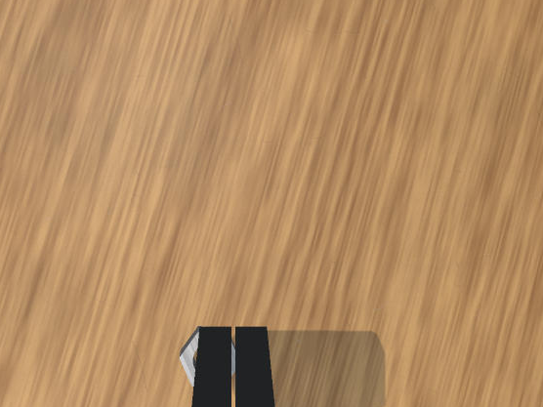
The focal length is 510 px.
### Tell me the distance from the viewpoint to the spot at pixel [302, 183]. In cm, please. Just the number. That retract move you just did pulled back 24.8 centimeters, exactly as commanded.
26.4

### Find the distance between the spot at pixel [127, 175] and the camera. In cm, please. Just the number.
25.3

